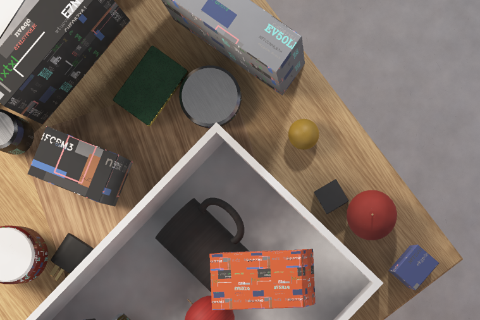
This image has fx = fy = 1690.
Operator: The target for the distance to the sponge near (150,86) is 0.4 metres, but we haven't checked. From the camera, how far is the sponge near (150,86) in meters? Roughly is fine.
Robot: 2.3
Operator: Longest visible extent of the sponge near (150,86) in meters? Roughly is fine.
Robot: 0.1
